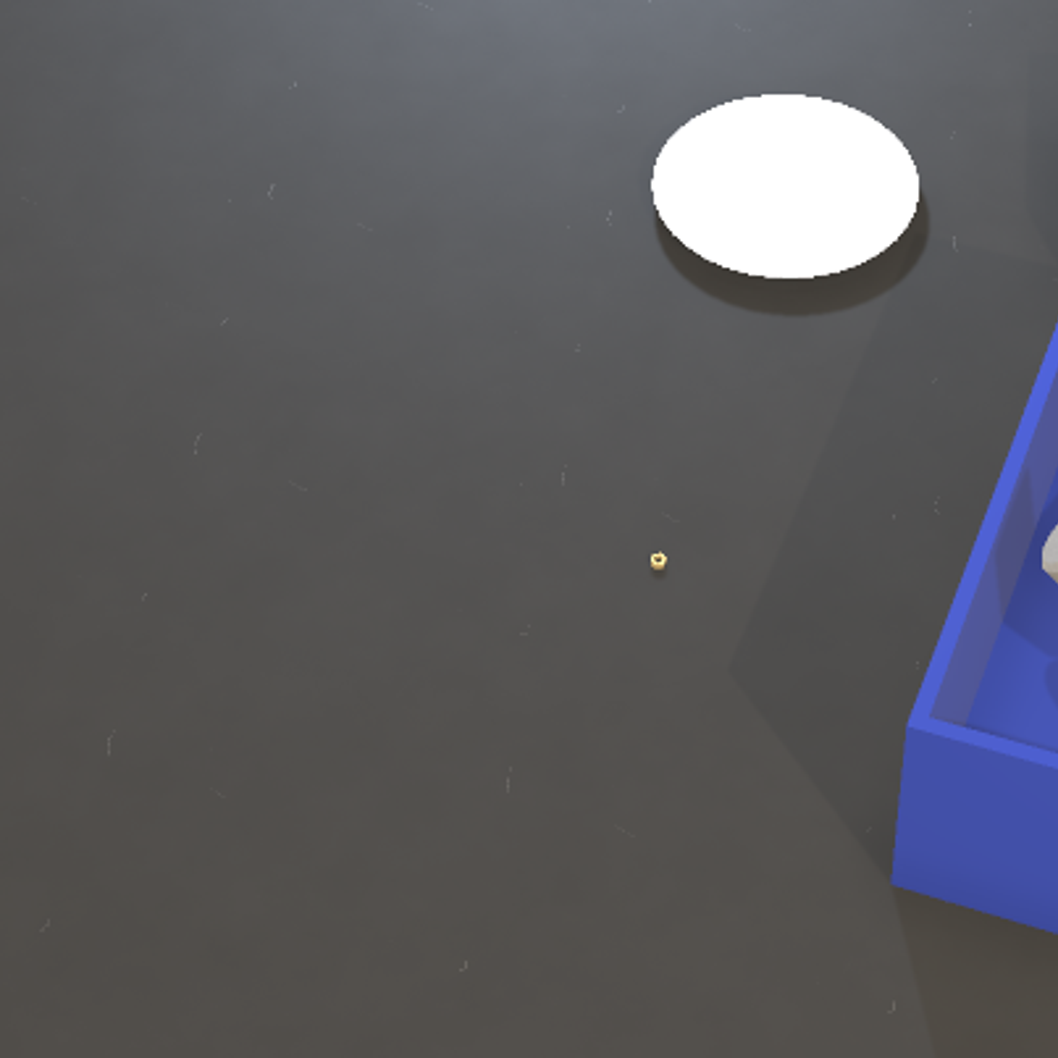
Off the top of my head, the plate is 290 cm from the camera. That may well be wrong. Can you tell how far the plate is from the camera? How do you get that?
Actual size ≈ 20.4 cm
Edge pixels: (655, 186), (917, 186)
Size in the image = 917 − 655 = 262 px
Focal length ≈ 2950 px
Depth = focal length × actual size ÷ size in the image = 2950 × 20.4 ÷ 262 = 229.7 cm
